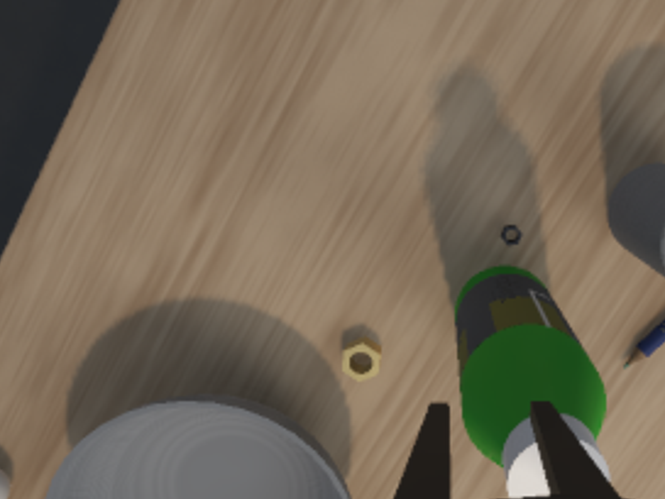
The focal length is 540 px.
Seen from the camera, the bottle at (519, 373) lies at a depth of 0.178 meters.
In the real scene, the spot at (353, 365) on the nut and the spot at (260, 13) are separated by 0.186 meters, point to point.
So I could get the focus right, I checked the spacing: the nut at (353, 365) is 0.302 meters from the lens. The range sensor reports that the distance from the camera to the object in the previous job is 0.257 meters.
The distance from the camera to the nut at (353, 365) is 0.302 meters.
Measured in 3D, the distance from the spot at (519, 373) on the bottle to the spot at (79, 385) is 0.257 meters.
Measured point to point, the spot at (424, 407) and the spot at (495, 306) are 0.103 meters apart.
